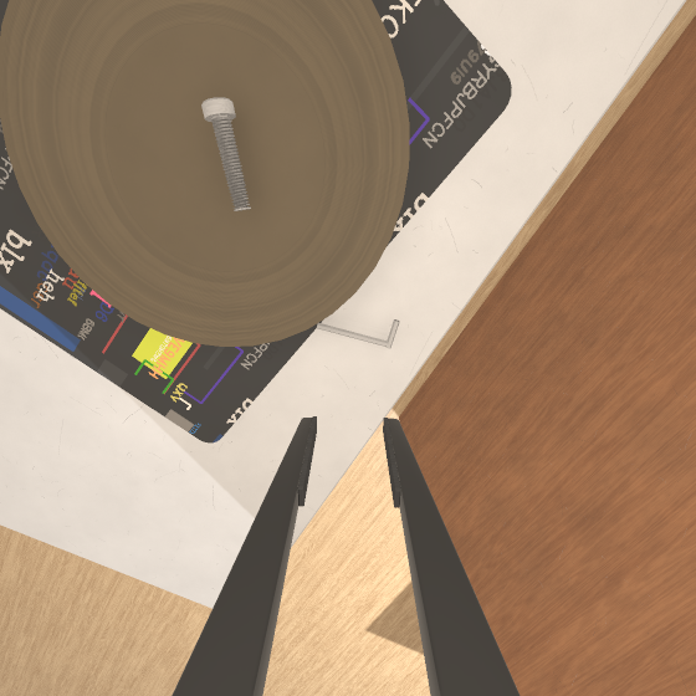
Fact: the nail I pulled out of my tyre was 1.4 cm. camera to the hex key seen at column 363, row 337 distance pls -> ~27.8 cm
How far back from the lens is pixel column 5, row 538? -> ~136.7 cm
